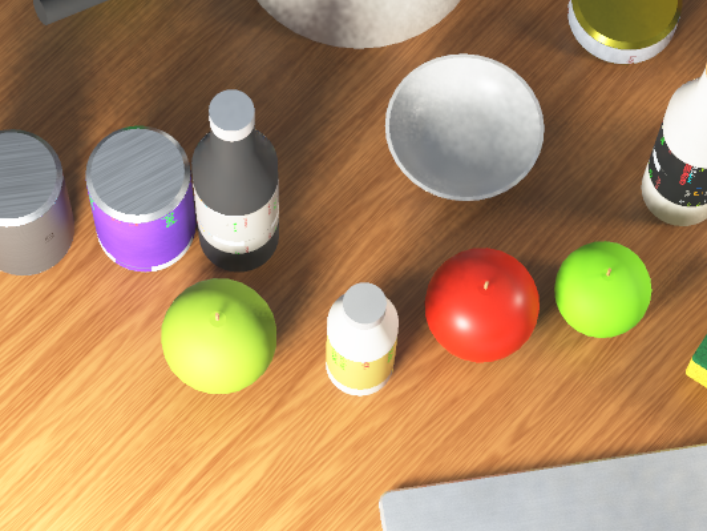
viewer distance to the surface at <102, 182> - 1.74 meters
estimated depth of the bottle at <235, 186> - 1.7 meters
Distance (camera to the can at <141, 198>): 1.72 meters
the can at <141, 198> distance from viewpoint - 1.72 meters
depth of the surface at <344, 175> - 1.85 meters
